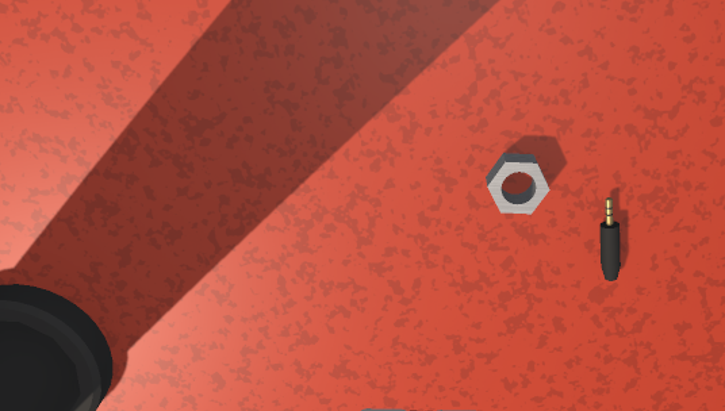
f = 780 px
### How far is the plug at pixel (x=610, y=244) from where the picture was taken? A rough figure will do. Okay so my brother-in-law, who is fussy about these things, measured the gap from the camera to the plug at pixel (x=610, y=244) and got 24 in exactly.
Using the given value, 24 in.

